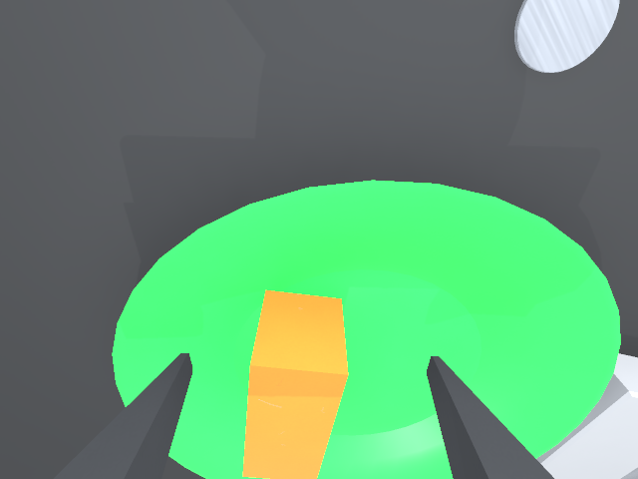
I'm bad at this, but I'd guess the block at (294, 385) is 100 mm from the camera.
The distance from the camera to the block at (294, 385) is 107 mm.
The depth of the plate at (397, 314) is 142 mm.
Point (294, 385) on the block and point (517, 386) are 113 mm apart.
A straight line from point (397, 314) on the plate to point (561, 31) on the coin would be 107 mm long.
